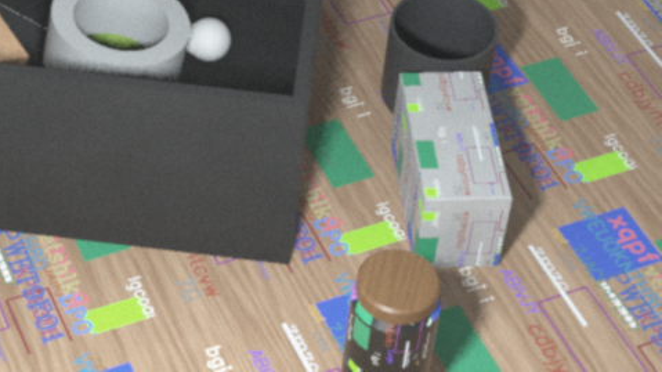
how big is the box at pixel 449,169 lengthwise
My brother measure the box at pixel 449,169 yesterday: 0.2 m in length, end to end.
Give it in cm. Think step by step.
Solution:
True size = 20.0 cm, as given
There's nothing to calculate: the length is 20.0 cm.
